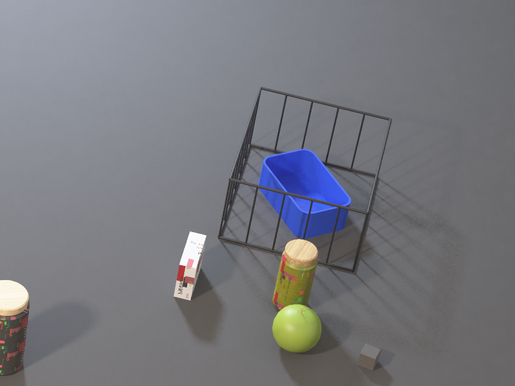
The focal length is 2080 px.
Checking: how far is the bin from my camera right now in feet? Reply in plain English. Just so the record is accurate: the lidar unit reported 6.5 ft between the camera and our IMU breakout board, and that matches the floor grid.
Around 12.5 ft.

